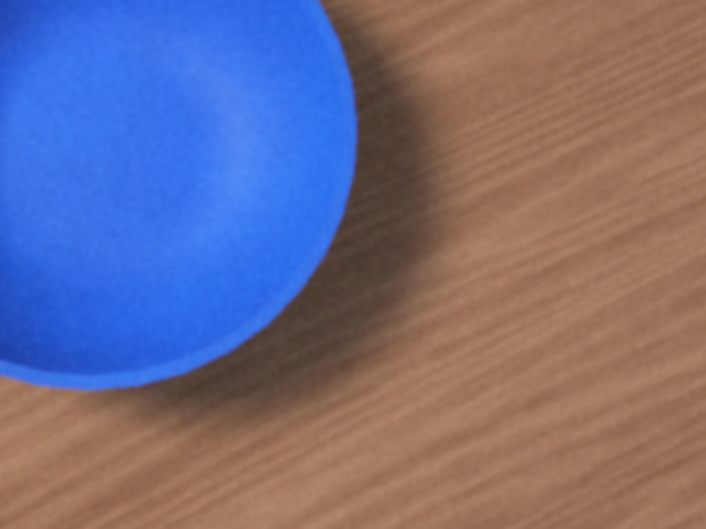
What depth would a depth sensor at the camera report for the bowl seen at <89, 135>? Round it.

25 centimetres

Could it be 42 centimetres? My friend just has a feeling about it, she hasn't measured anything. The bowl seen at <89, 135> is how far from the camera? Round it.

25 centimetres

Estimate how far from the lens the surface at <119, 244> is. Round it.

25 centimetres

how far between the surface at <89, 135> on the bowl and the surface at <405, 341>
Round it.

9 centimetres

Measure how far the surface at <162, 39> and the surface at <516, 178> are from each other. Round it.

10 centimetres

